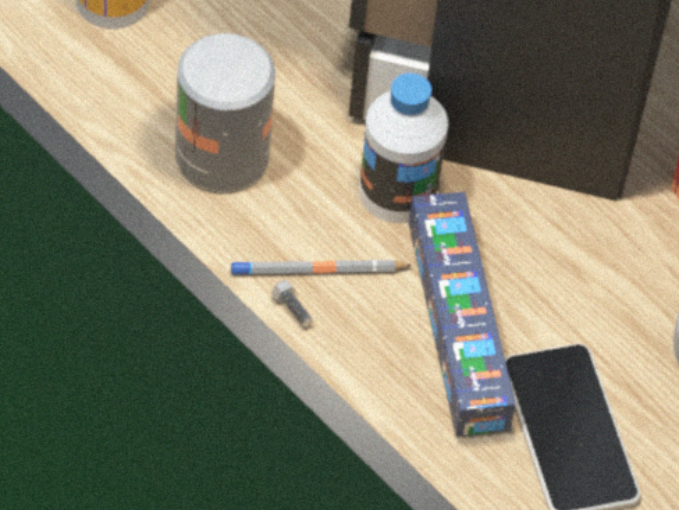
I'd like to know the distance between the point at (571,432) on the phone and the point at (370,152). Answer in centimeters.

26

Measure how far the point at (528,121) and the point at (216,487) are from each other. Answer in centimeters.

47

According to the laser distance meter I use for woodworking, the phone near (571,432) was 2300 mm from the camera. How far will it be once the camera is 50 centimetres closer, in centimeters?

180

